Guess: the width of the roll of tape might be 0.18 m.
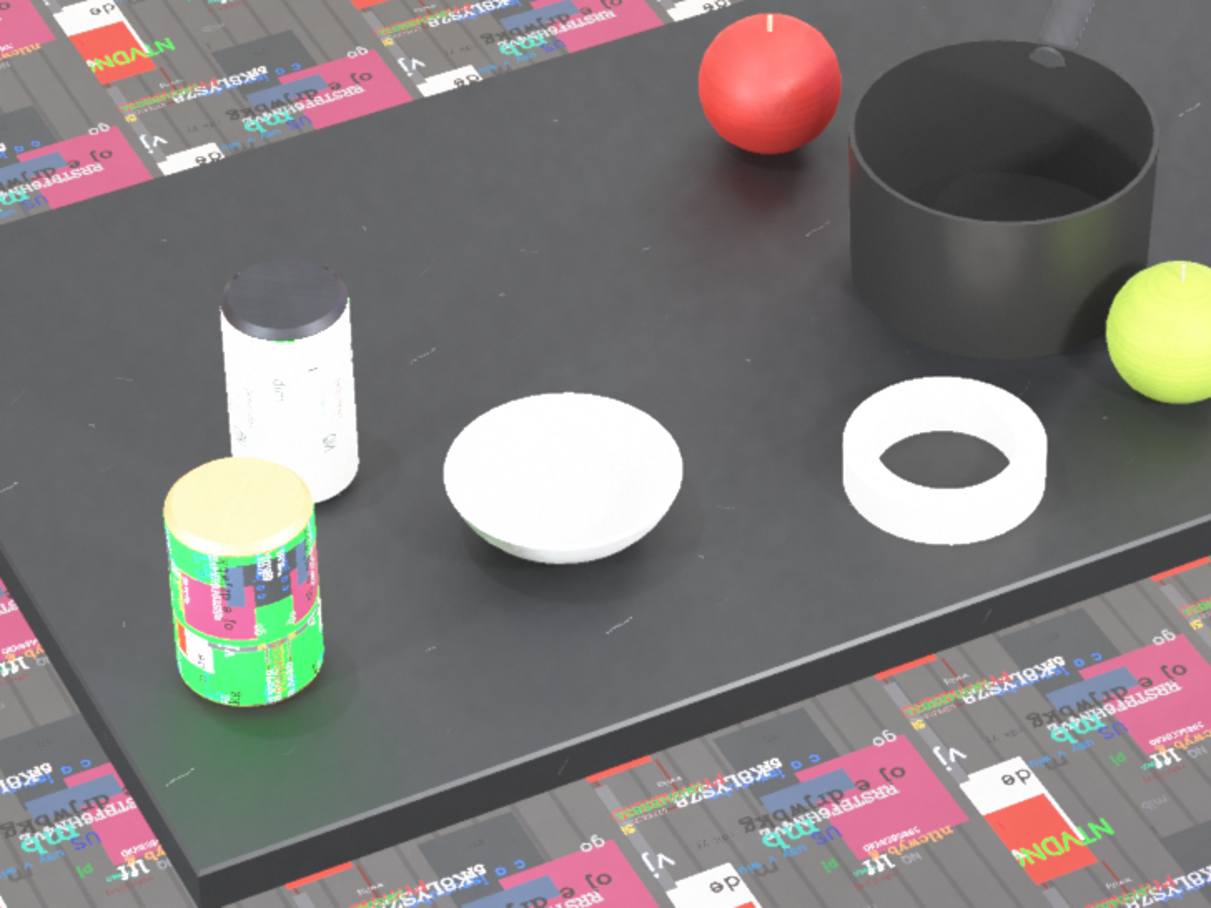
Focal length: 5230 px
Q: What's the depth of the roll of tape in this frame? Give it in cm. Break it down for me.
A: Actual span ≈ 10.6 cm
Endpoints: (844, 460), (1045, 460)
Span in the image = 1045 - 844 = 201 px
Depth = focal length * actual span / span in the image = 5230 * 10.6 / 201 = 275.8 cm
